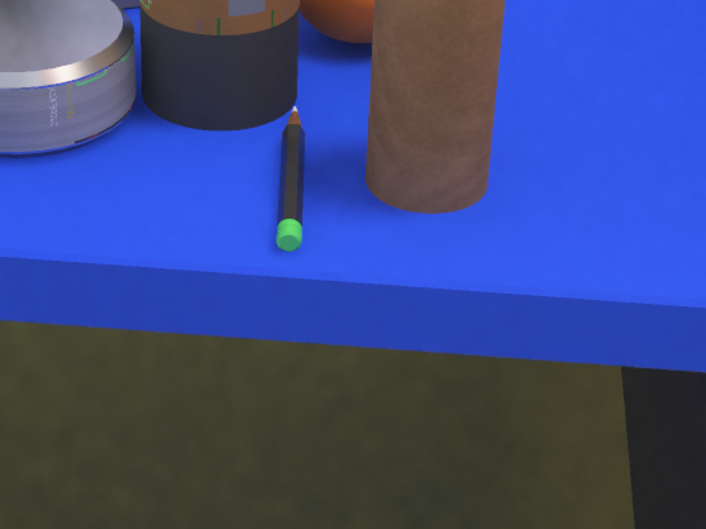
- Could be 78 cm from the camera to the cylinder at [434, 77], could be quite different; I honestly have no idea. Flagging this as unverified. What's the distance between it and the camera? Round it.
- 63 cm
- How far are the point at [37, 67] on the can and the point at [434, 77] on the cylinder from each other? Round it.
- 14 cm
